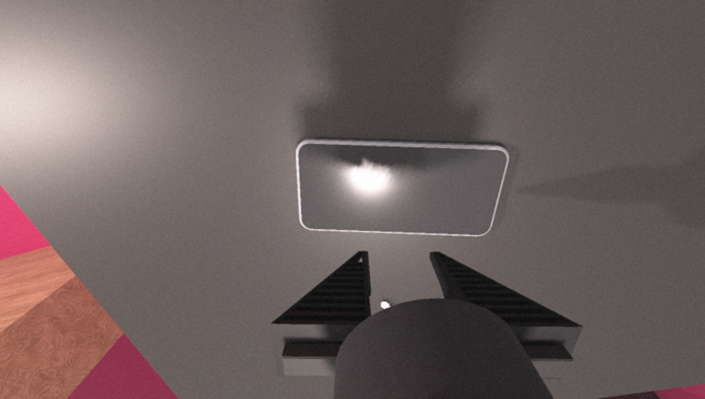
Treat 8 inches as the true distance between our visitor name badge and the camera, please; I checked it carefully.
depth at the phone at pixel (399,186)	9 inches
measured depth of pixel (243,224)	10 inches
